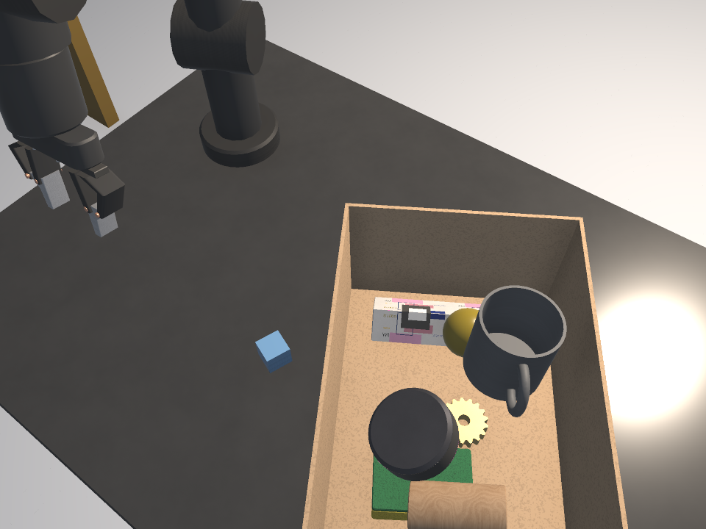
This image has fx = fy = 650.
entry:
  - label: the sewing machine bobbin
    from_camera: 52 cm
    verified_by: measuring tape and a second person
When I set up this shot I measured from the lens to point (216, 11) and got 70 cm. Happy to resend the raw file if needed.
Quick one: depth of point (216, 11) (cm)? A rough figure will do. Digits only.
70
